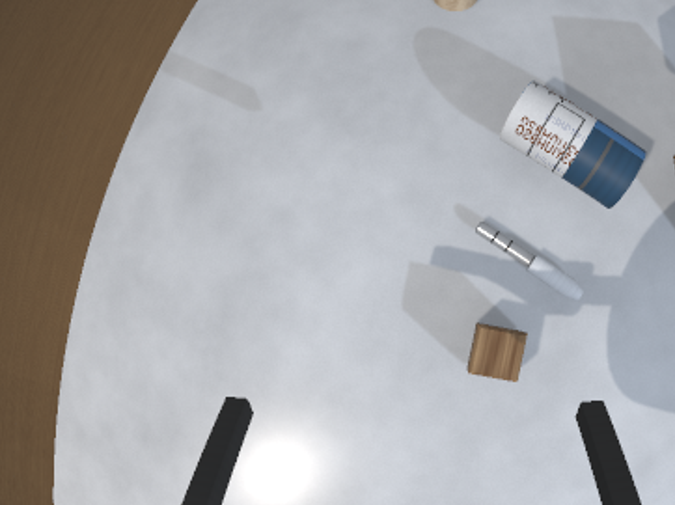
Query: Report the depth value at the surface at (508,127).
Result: approximately 0.172 meters
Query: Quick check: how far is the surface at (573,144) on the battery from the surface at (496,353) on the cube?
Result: approximately 0.094 meters
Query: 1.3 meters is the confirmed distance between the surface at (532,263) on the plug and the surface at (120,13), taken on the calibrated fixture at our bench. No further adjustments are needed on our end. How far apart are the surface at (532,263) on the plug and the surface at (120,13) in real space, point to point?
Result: 1.3 meters
